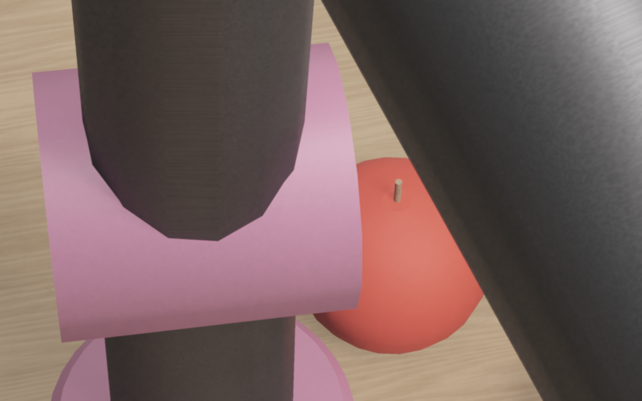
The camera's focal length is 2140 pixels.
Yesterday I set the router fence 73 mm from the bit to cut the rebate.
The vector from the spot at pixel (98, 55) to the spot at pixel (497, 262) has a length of 215 mm.
